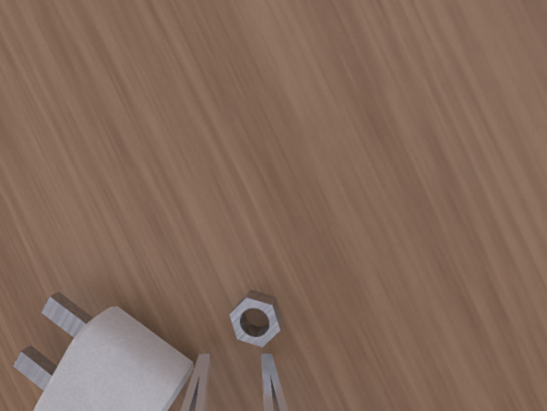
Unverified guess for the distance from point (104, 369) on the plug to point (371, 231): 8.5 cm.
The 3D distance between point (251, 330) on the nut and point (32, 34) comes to 11.3 cm.
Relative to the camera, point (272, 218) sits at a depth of 10.8 cm.
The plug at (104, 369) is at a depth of 9.6 cm.
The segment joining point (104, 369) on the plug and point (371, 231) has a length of 8 cm.
